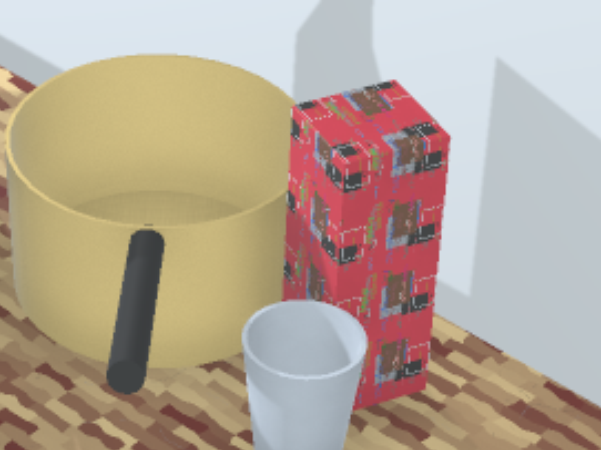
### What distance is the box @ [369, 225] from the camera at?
approx. 1.42 metres

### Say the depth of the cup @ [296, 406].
approx. 1.4 metres

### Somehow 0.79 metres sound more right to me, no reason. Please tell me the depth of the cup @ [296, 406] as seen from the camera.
approx. 1.4 metres

